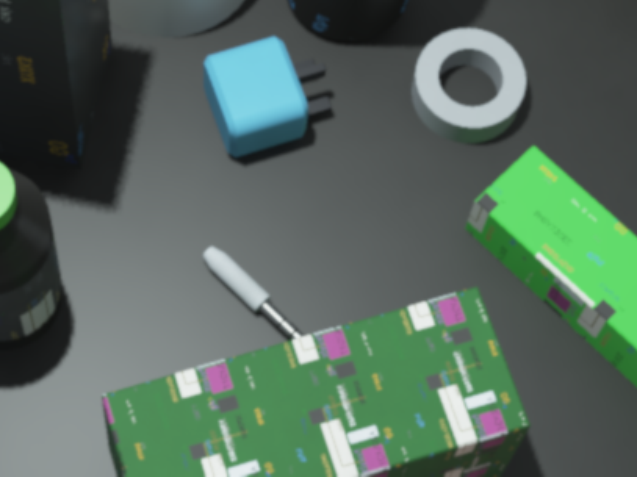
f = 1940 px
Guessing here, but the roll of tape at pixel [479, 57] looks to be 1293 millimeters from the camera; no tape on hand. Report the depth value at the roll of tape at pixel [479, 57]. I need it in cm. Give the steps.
Physical span ~ 5.3 cm
Endpoints: (415, 72), (521, 99)
Apparent span = sqrt((521 - 415)**2 + (99 - 72)**2) = 109 px
Depth = focal length * physical span / apparent span = 1940 * 5.3 / 109 = 94.3 cm
